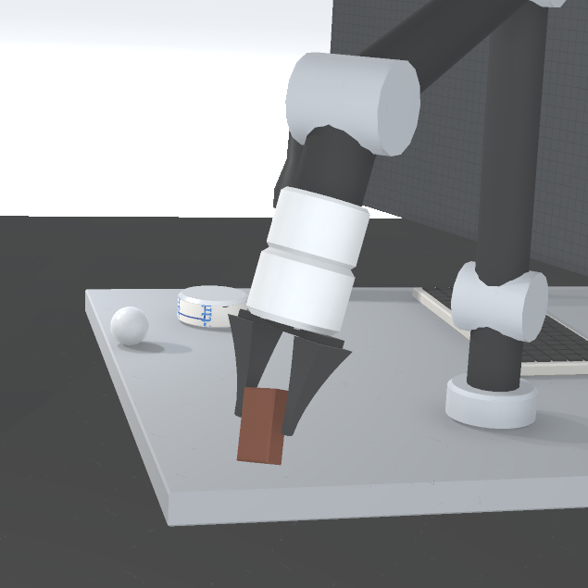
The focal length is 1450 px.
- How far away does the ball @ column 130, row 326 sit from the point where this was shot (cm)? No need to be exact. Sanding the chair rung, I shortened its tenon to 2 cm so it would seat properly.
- 160 cm
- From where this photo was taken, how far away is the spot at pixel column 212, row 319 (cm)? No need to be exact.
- 169 cm
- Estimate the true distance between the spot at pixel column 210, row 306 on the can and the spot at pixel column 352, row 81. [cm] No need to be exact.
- 72 cm
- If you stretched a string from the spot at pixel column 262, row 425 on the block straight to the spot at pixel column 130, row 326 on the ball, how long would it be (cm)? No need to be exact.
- 59 cm
